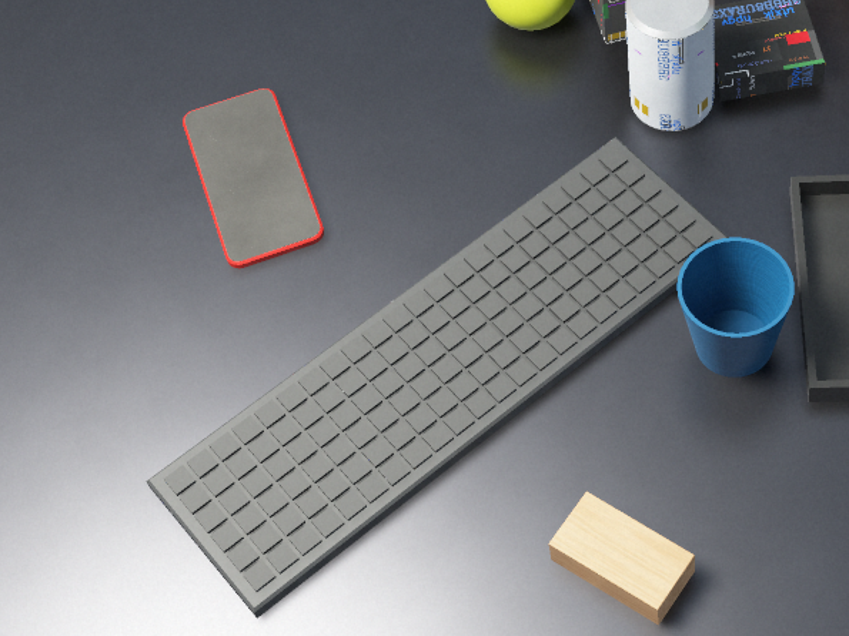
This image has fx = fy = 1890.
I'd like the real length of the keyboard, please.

0.43 m

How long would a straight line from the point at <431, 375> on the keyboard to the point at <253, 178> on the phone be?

0.23 m

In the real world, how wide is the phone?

0.07 m

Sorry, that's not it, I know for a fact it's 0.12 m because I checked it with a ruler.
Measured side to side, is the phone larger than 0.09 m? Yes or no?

Yes

